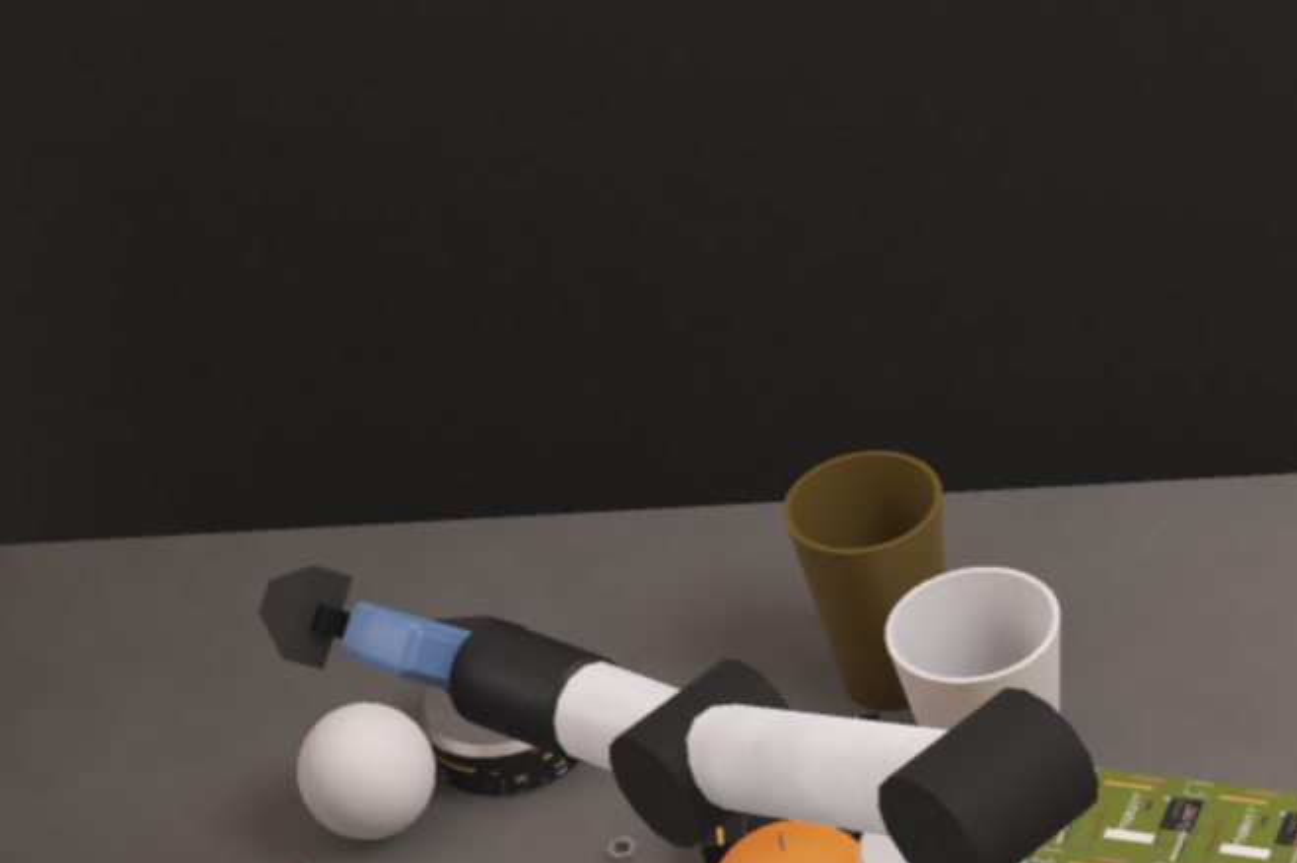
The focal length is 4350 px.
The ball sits 2.09 meters from the camera.
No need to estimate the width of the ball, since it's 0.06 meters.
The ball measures 0.06 meters across.
